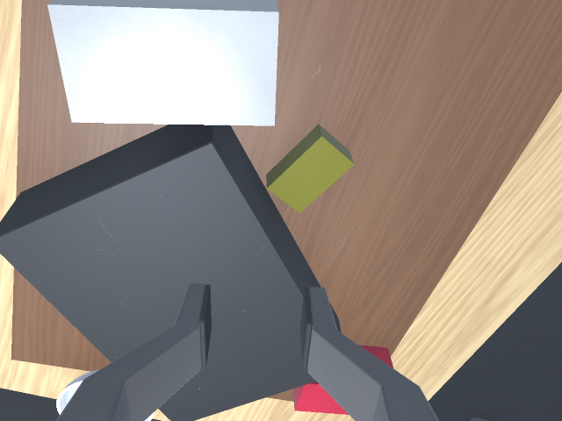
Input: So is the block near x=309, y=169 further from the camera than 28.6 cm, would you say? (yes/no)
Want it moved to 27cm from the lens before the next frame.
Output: yes
